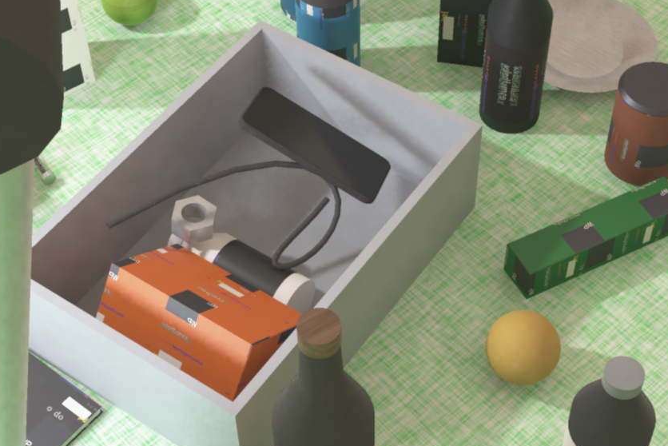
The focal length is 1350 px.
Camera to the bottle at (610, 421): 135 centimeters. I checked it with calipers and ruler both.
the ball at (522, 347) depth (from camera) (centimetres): 156
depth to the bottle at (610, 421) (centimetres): 135
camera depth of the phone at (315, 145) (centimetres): 170
